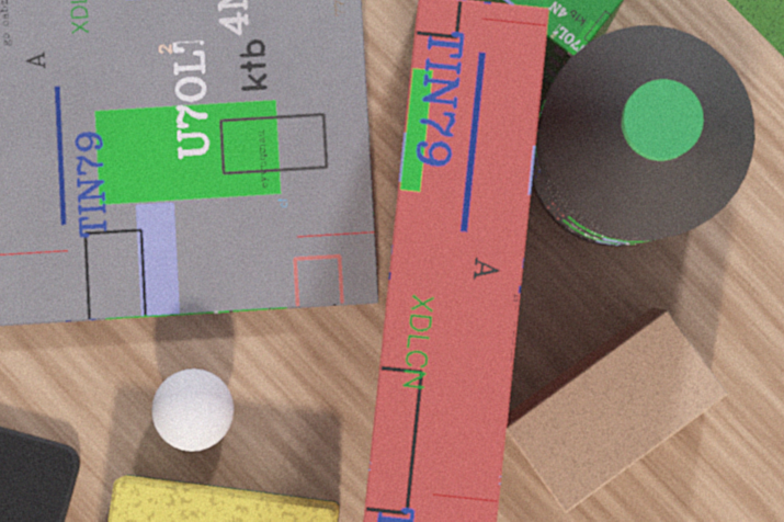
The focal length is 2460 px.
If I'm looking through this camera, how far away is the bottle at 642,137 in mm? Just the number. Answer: 930
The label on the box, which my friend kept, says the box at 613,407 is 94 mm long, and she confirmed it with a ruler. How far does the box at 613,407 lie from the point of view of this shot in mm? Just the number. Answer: 1151
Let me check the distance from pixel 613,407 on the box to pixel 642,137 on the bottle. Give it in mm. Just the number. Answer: 248
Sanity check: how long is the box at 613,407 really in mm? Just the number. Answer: 94
